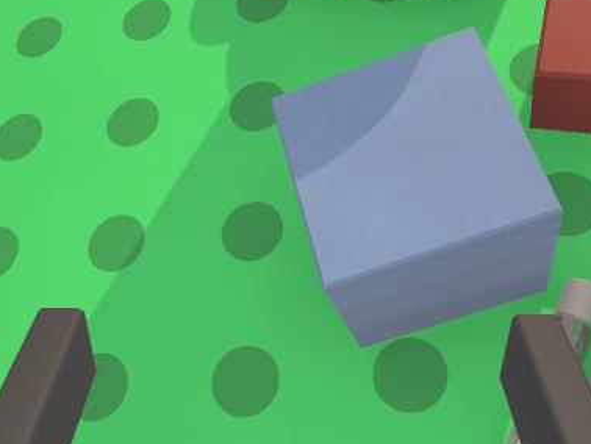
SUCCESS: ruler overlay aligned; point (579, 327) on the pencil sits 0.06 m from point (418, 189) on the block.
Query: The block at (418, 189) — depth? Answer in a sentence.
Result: The depth of the block at (418, 189) is 0.16 m.
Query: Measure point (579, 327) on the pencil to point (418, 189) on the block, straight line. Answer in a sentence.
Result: Measured in 3D, the distance from point (579, 327) on the pencil to point (418, 189) on the block is 0.06 m.
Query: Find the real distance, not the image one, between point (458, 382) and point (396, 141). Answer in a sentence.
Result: The segment joining point (458, 382) and point (396, 141) has a length of 0.07 m.
